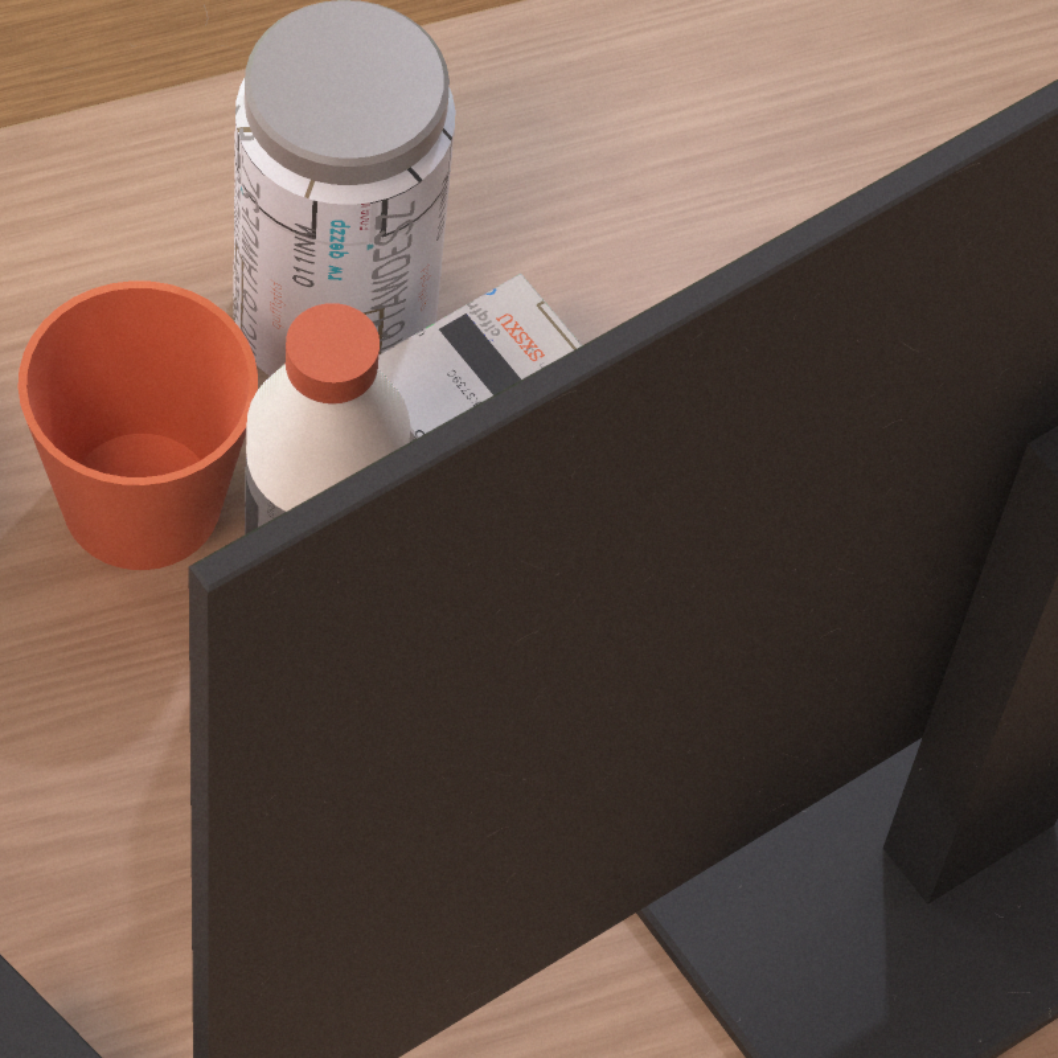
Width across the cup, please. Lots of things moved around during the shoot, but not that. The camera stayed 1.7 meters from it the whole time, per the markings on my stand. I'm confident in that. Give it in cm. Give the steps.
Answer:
Distance ≈ 170.0 cm (given)
Edges: (18, 385), (239, 456)
Size in the image = sqrt((239 - 18)^2 + (456 - 385)^2) = 232 px
Focal length ≈ 3880 px
True size = distance * size in the image / focal length = 170.0 * 232 / 3880 = 10.2 cm
